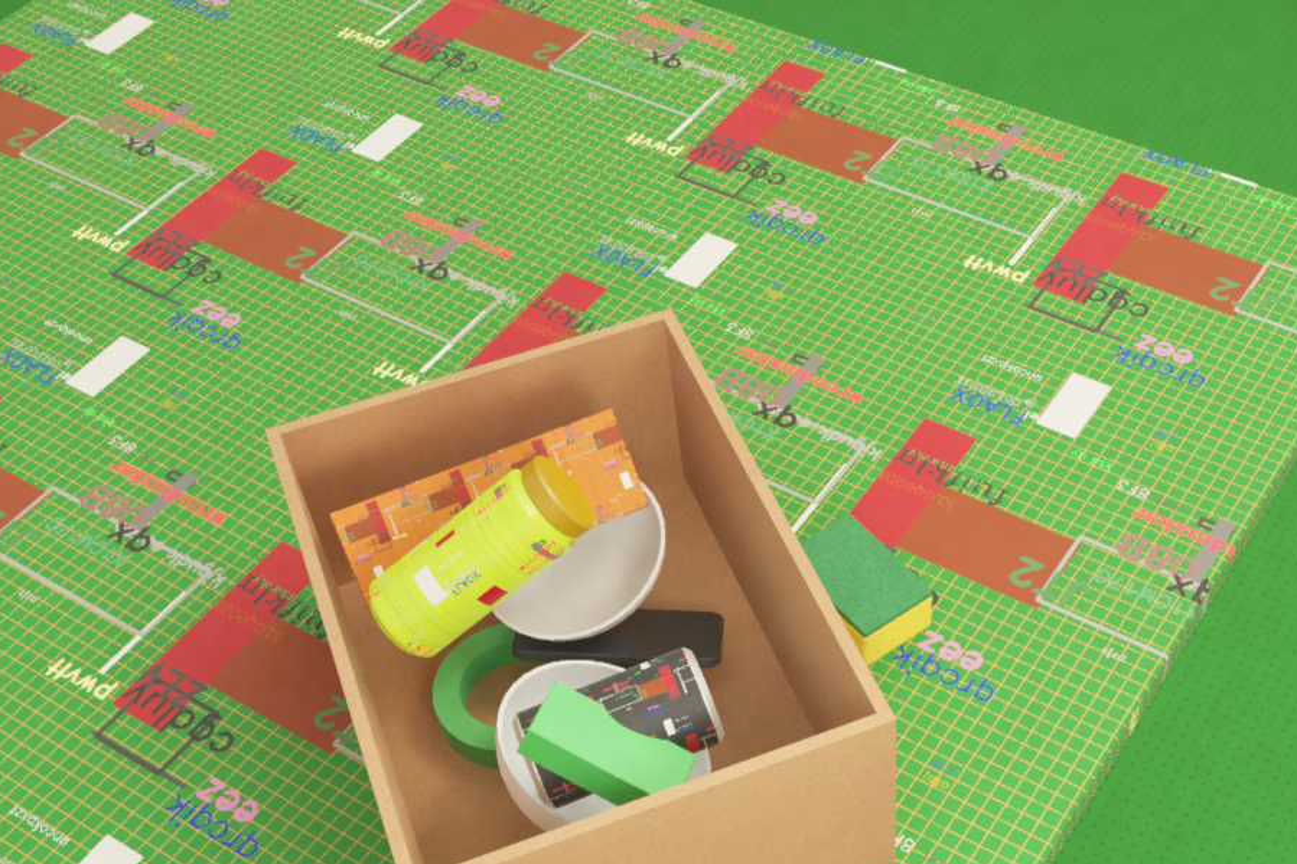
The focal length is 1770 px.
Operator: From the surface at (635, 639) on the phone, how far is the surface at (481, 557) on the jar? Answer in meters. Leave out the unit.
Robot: 0.181
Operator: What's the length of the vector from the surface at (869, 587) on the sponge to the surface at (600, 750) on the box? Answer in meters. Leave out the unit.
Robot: 0.285
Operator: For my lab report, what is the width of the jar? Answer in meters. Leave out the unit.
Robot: 0.06
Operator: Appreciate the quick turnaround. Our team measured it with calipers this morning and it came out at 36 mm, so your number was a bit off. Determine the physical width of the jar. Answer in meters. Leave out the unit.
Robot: 0.036
